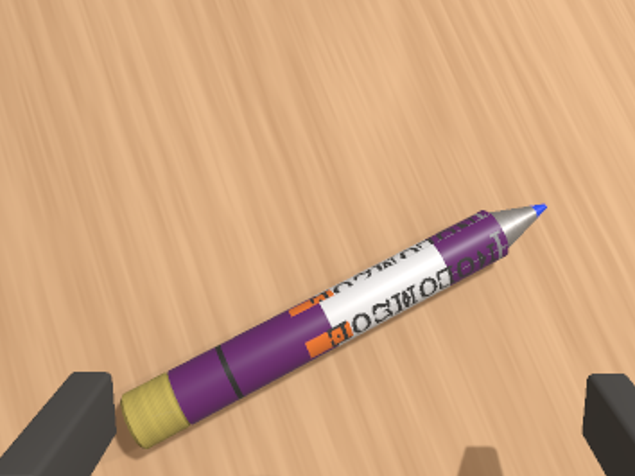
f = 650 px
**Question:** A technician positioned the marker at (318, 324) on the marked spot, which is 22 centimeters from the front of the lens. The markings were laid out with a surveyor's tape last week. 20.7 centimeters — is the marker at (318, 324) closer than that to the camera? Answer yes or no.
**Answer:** no

